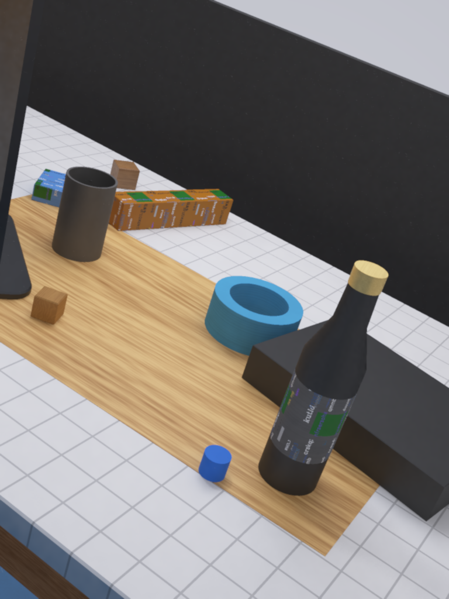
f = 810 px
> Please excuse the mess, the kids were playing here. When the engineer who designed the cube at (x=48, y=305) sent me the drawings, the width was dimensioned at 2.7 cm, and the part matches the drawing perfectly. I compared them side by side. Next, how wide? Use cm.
2.7 cm
